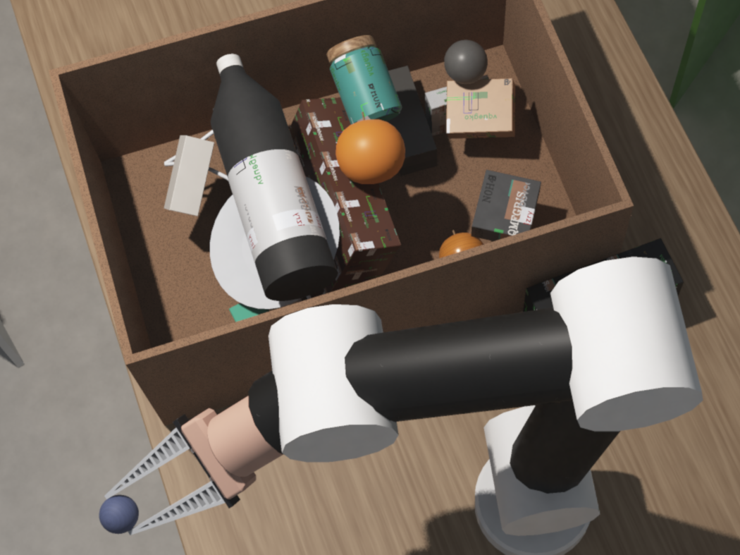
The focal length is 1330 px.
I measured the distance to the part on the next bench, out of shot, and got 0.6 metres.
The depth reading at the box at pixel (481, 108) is 1.74 metres.
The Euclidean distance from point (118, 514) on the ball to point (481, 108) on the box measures 0.71 metres.
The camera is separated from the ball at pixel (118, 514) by 1.35 metres.
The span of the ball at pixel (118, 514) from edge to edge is 0.04 metres.
